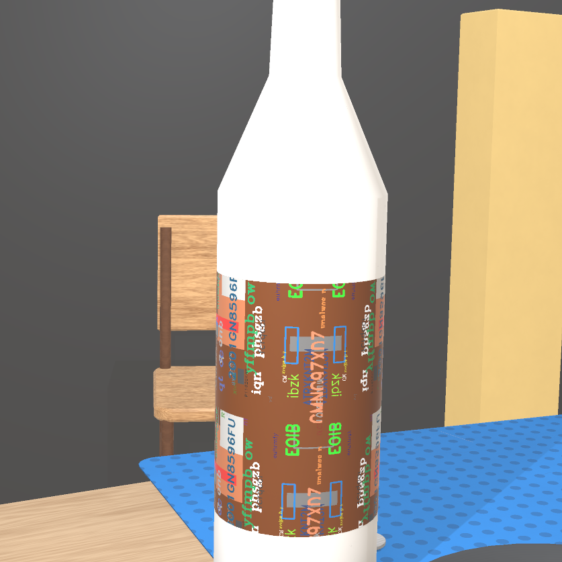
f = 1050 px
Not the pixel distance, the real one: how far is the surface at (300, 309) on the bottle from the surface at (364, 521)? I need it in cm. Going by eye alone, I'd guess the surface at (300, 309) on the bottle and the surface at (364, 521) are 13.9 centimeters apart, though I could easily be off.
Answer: A string stretched from the surface at (300, 309) on the bottle to the surface at (364, 521) would measure 10.3 centimeters.
